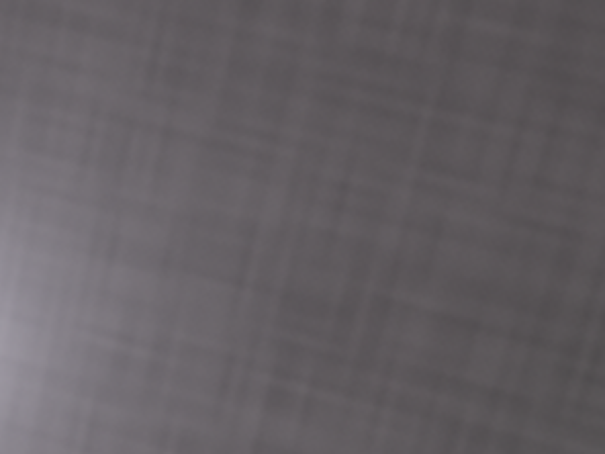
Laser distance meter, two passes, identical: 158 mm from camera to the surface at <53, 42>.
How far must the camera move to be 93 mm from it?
65 mm.
